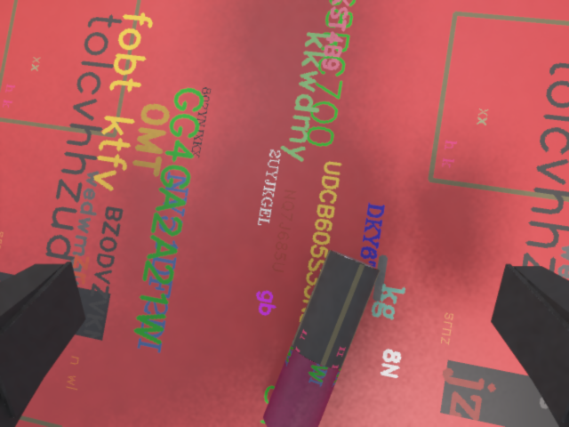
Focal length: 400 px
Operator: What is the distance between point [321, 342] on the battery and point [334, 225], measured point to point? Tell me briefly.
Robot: Just about 48 mm.
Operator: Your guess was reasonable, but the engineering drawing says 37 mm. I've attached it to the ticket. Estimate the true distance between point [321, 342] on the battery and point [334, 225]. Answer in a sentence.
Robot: I get 37 mm.
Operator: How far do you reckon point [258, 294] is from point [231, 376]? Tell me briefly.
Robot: 28 mm
